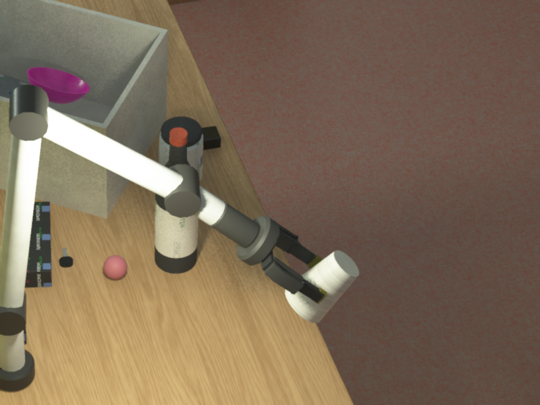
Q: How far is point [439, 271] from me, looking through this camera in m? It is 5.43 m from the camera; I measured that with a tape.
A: 5.43
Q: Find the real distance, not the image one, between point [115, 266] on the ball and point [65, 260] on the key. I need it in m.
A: 0.12
